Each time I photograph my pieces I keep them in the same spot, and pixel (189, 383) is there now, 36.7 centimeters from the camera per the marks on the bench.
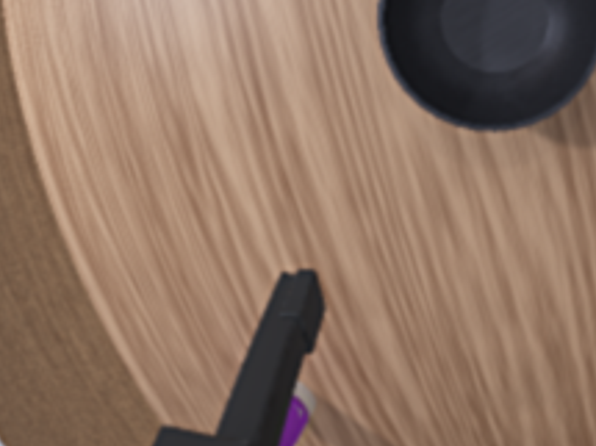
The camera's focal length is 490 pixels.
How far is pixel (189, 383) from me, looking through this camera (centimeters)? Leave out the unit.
36.7
